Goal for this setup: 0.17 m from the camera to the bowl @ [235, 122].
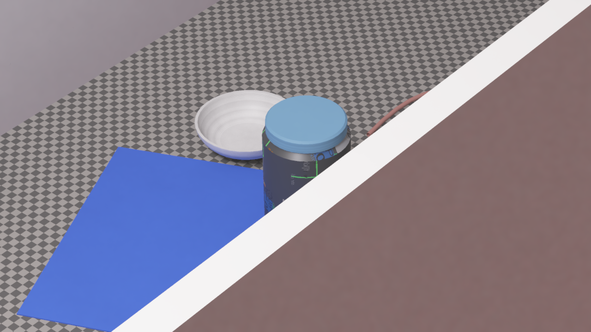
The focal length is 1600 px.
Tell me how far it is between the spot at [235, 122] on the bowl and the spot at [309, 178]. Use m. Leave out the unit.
0.25
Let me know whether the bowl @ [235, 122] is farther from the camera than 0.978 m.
yes
